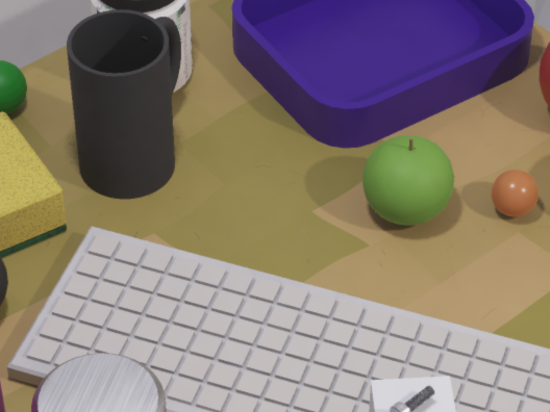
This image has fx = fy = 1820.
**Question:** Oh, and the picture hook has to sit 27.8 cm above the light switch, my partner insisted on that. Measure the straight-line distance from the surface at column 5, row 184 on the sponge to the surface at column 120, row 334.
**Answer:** 13.7 cm

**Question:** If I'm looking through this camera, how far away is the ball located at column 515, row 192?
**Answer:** 123.2 cm

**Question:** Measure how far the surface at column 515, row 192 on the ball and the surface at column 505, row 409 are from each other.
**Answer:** 17.8 cm

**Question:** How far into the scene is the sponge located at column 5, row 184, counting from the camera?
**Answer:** 121.8 cm

